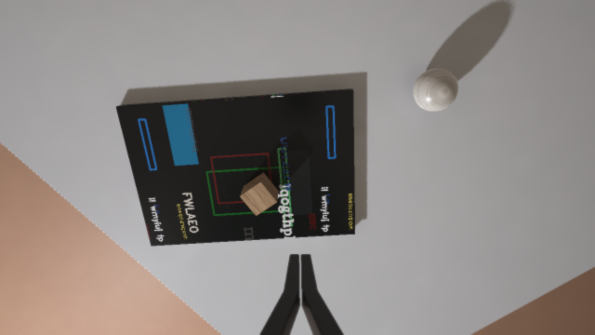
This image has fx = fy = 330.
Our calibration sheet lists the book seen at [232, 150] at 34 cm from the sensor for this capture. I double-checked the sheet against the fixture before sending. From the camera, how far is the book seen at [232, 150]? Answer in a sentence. The depth is 34 cm.
